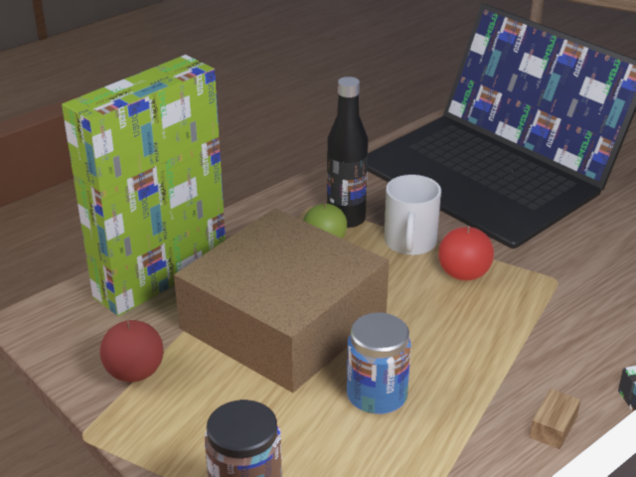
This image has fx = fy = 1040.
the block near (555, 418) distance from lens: 1.21m.
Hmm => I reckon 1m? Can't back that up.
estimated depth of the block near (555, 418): 1.21m.
